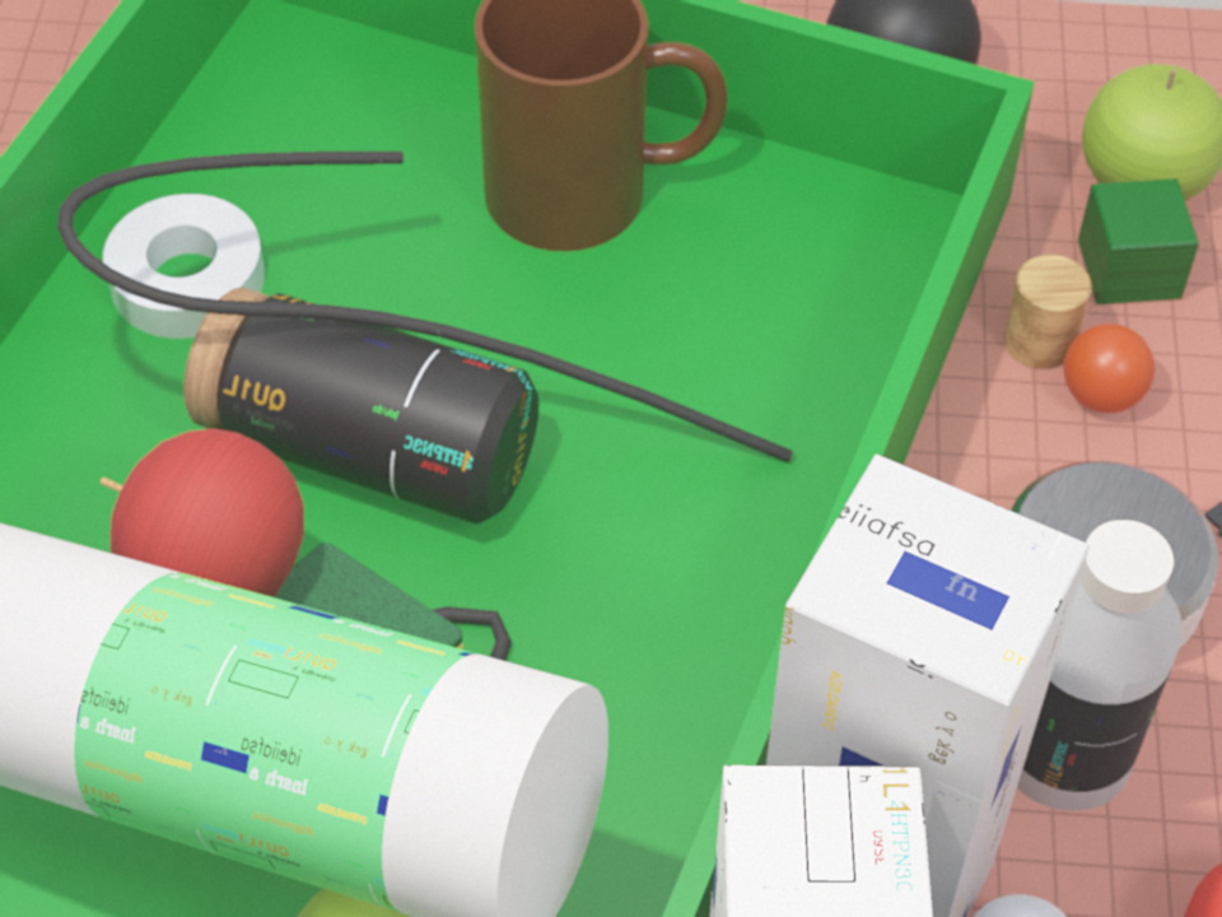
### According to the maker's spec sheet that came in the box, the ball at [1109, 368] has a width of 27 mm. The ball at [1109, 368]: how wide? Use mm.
27

